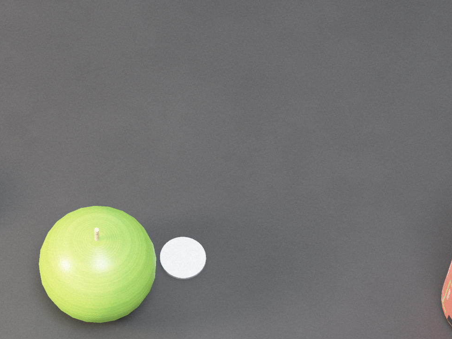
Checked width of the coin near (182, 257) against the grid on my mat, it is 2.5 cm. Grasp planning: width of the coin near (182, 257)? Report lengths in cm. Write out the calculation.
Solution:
Physical size ≈ 2.5 cm (from the question)
So the width is 2.5 cm.
